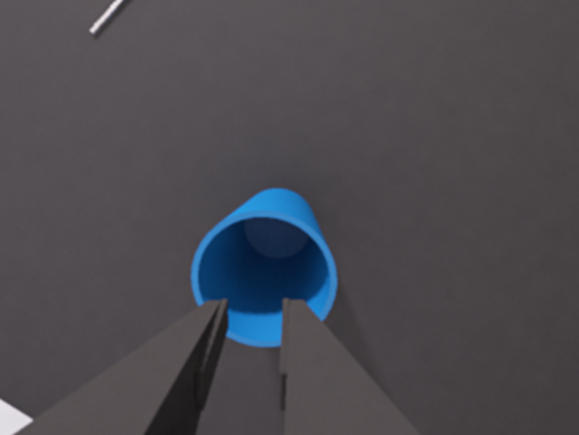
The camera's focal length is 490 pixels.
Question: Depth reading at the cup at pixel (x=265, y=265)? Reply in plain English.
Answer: In camera coordinates, the cup at pixel (x=265, y=265) has a depth of 30.5 cm.

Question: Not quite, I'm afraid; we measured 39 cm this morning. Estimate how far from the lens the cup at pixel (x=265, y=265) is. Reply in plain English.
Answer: The cup at pixel (x=265, y=265) sits 39 cm from the camera.

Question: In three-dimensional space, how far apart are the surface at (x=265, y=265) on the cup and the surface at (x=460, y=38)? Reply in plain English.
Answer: The Euclidean distance from the surface at (x=265, y=265) on the cup to the surface at (x=460, y=38) measures 22.8 cm.

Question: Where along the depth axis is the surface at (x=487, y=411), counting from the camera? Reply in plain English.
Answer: Seen from the camera, the surface at (x=487, y=411) lies at a depth of 44 cm.

